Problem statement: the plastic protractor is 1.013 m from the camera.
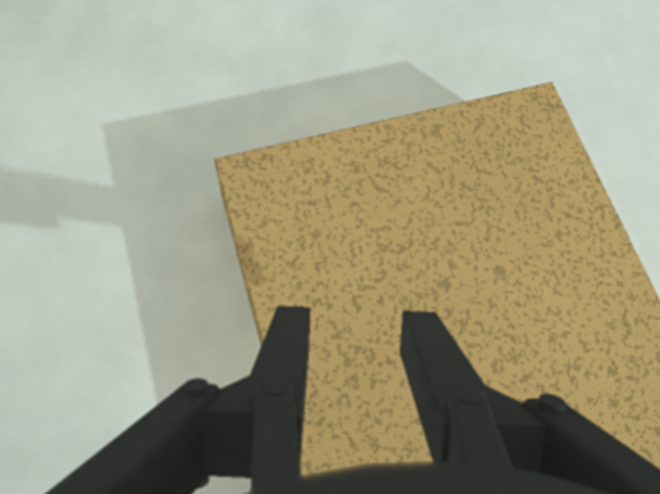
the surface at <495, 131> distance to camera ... 0.214 m
